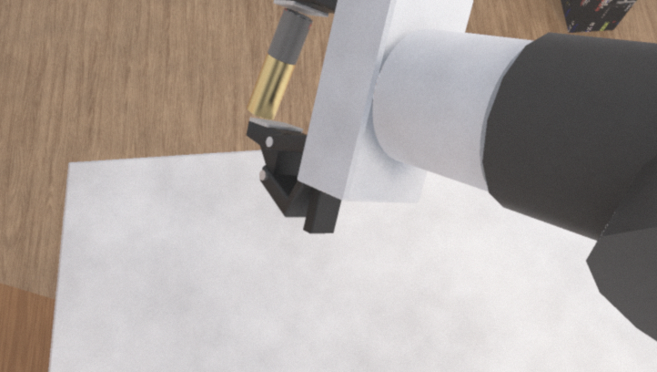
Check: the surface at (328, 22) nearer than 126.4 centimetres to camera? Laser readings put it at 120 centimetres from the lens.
Yes.
